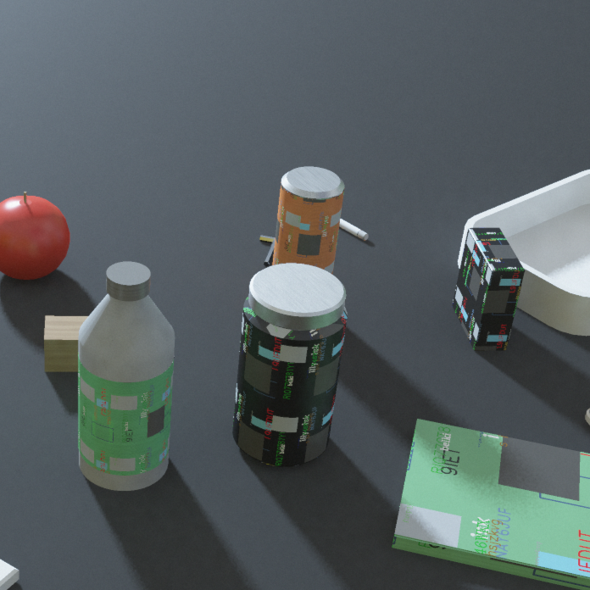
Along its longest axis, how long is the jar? 15.1 cm
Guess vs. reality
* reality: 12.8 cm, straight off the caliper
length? 12.8 cm
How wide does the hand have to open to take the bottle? 5.5 cm
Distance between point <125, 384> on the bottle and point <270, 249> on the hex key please 31.9 cm
